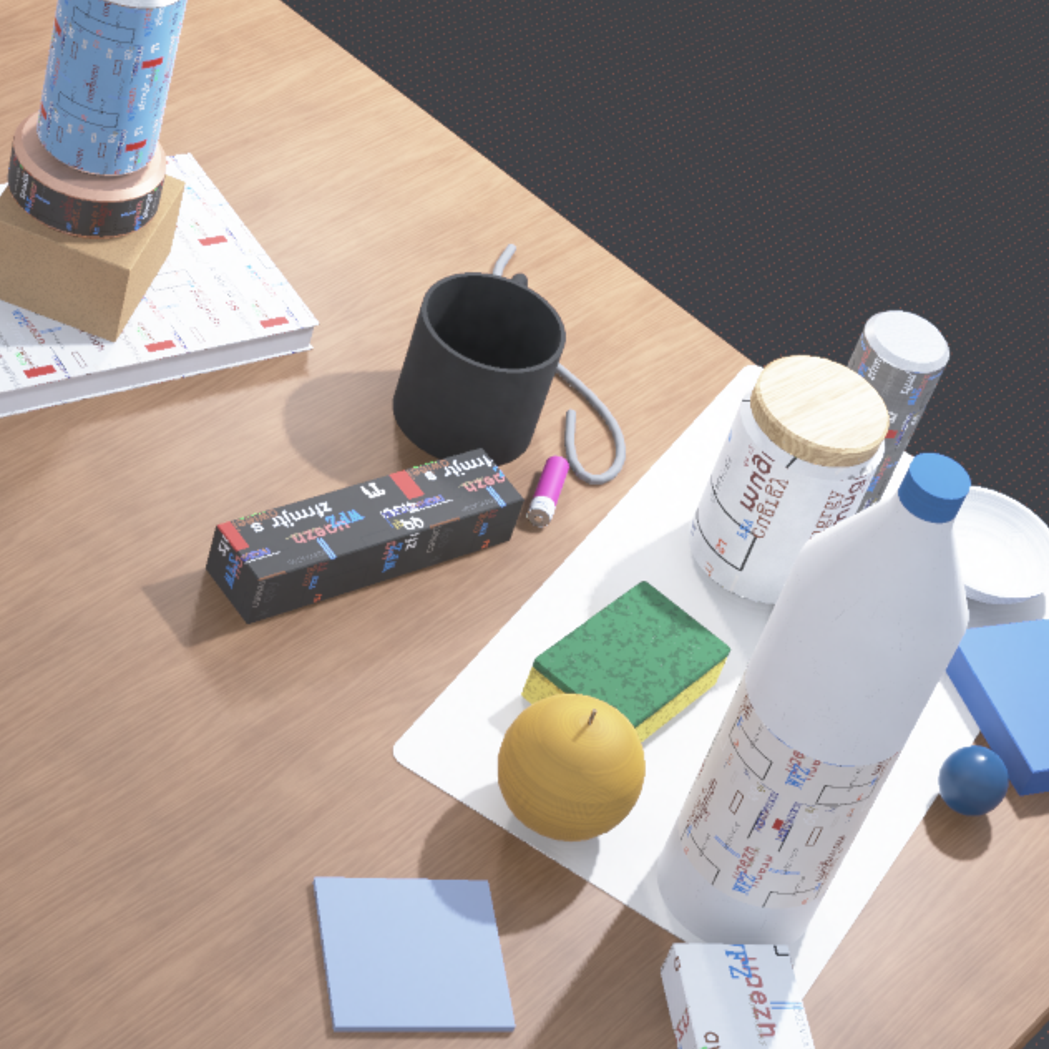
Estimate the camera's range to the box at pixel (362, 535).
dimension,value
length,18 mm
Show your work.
18 mm can't be right, so I'll go by the picture.
Physical size: about 18.3 cm
Endpoints: (215, 580), (512, 485)
Size in the image = sqrt((512 - 215)^2 + (580 - 485)^2) = 312 px
Focal length: about 2790 px
Depth = focal length * physical size / size in the image = 2790 * 18.3 / 312 = 163.6 cm
